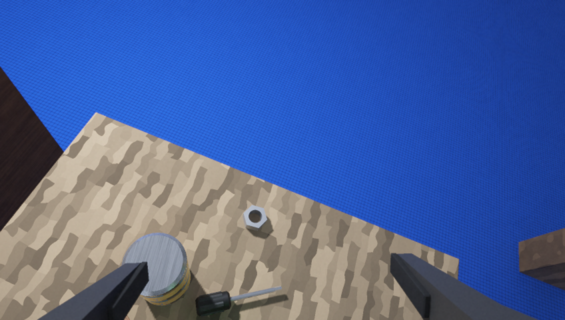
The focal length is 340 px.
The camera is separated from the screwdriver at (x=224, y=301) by 448 mm.
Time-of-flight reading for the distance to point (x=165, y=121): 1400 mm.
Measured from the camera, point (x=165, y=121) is 1400 mm away.
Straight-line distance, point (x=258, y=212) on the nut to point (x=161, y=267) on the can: 199 mm.
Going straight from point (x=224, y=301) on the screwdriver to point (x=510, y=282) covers 1388 mm.
